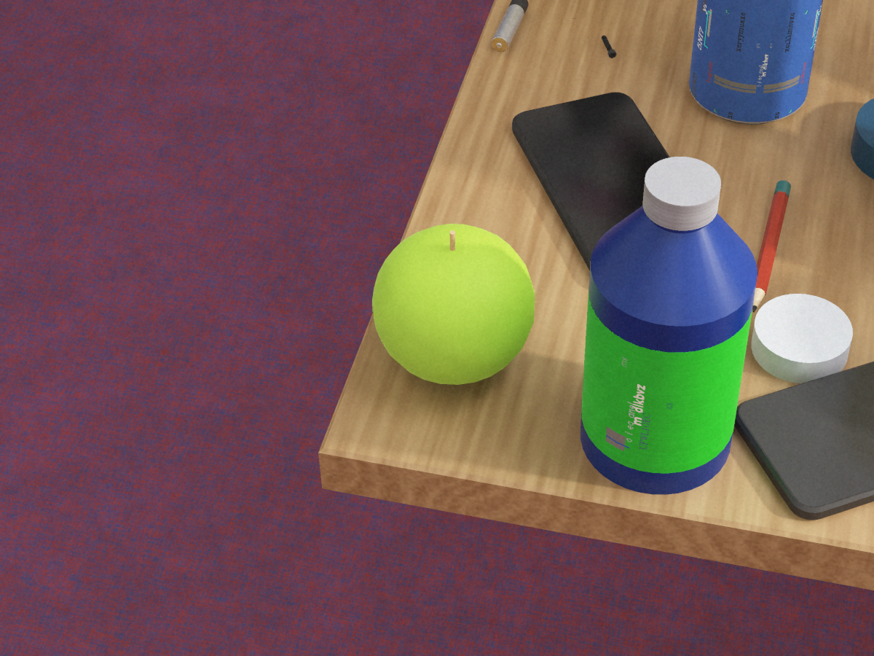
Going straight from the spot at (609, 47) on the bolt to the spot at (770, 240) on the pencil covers 184 millimeters.
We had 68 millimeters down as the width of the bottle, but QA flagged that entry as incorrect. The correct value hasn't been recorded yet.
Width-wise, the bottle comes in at 67 millimeters.
